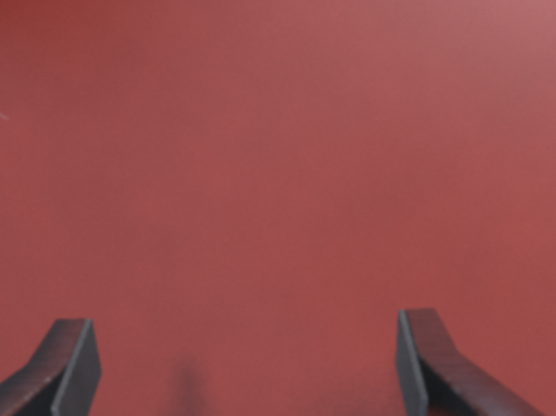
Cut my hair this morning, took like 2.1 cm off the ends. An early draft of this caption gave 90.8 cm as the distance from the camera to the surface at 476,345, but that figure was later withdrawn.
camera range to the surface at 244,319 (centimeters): 24.6
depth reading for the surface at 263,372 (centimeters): 24.8
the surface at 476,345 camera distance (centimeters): 22.3
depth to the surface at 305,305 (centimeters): 23.9
